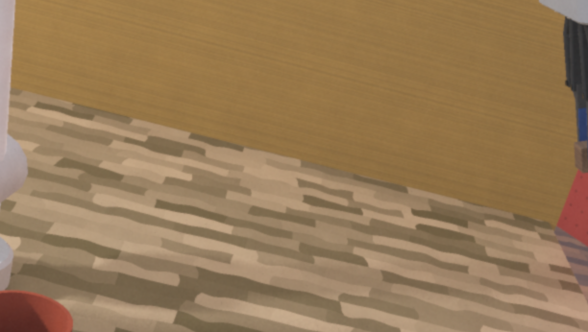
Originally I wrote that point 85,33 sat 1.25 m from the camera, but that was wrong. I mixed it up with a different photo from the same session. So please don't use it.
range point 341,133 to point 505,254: 0.29 m
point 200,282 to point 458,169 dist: 0.524 m
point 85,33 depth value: 1.359 m
